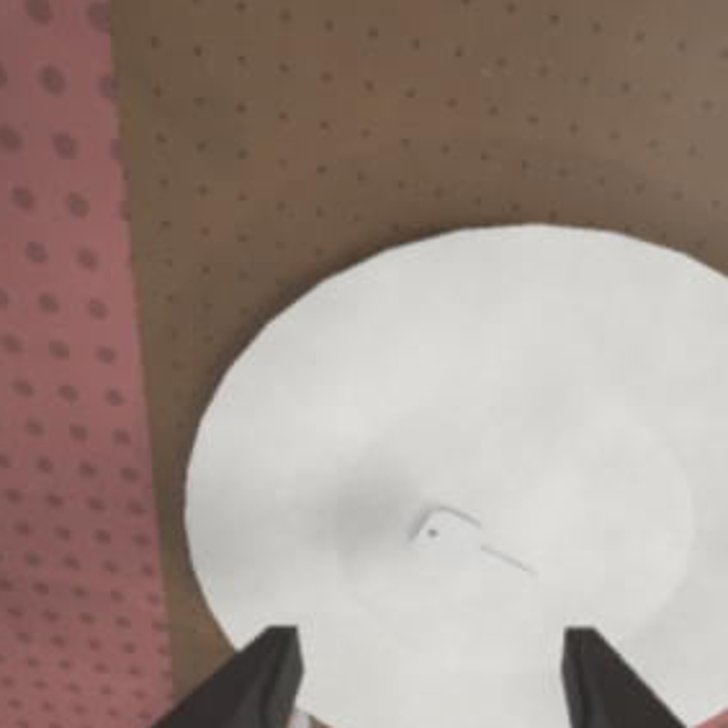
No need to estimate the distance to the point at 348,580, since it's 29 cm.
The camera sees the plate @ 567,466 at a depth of 25.1 cm.
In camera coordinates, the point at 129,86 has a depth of 23.6 cm.
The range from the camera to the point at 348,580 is 29 cm.
